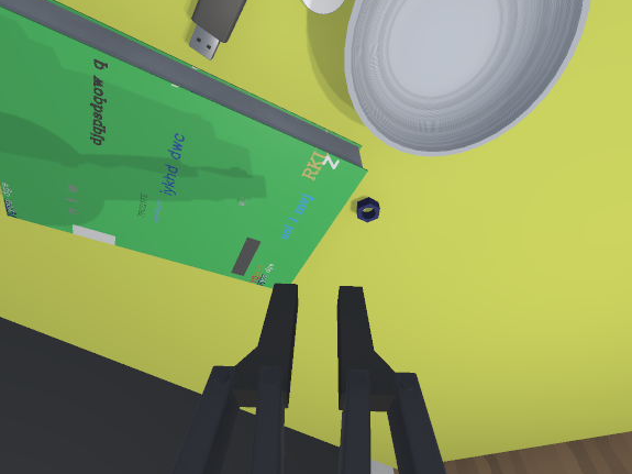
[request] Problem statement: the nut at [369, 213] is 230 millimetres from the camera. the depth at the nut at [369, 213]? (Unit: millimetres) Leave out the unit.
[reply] 230
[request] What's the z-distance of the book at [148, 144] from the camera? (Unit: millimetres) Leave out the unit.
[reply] 161
